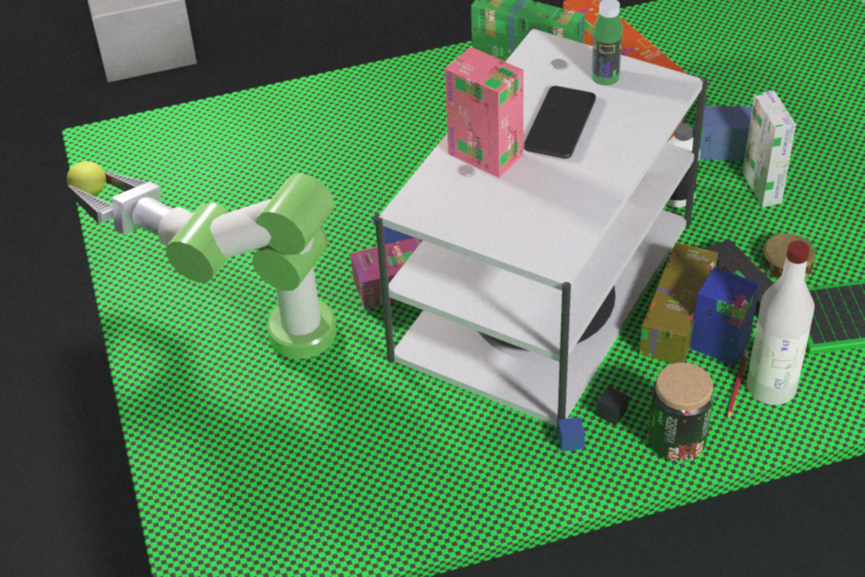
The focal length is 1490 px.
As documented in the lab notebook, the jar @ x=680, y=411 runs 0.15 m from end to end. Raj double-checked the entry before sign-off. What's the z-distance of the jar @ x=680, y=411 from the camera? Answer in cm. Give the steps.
Actual span = 15.0 cm (from the question)
Edge pixels: (673, 459), (687, 363)
Span in pixels = sqrt((687 - 673)^2 + (459 - 363)^2) = 97 px
Depth = focal length * actual span / span in pixels = 1490 * 15.0 / 97 = 230.4 cm
